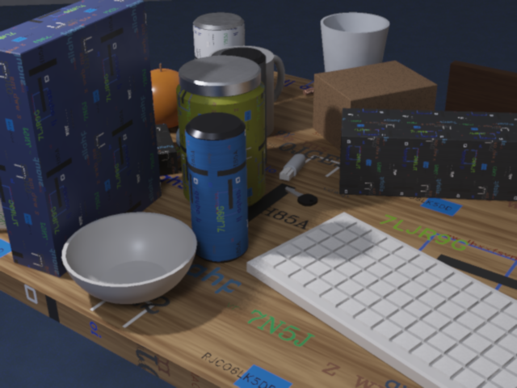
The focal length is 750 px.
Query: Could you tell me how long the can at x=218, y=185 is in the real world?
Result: Approximately 13.9 cm
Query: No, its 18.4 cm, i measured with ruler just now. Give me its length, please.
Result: 18.4 cm
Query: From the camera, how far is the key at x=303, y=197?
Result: Approximately 106.2 cm
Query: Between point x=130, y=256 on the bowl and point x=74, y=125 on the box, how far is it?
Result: Approximately 17.6 cm
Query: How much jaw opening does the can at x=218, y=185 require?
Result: Approximately 6.8 cm
